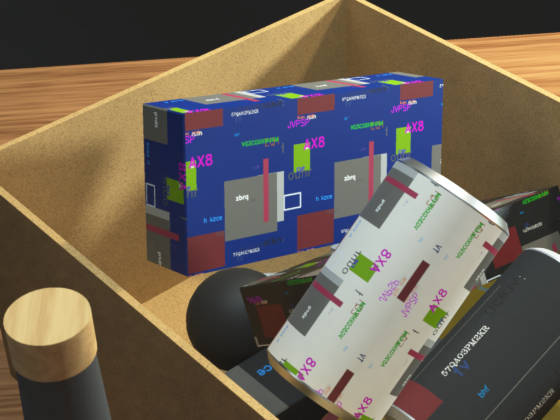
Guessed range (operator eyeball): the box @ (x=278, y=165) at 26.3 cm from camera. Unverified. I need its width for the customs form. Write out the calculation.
Depth ≈ 72.6 cm
Opposite edges: (284, 86), (305, 250)
Apparent size = sqrt((305 - 284)^2 + (250 - 86)^2) = 165 px
Focal length ≈ 1320 px
Actual size = depth * apparent size / focal length = 72.6 * 165 / 1320 = 9.1 cm
